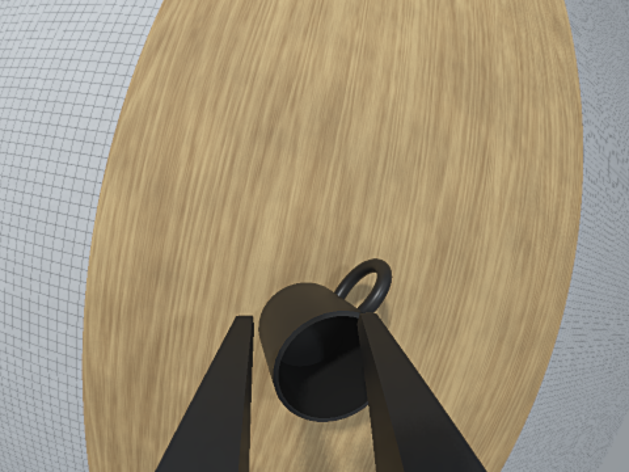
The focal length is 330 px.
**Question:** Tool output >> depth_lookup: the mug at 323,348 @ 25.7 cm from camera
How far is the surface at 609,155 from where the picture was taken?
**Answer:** 160.7 cm.

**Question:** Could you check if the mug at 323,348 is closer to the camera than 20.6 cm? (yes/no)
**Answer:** No.

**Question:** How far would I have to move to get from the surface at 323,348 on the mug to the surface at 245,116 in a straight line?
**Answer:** 19.4 cm.

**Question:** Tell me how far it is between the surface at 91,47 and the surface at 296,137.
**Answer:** 111.7 cm.

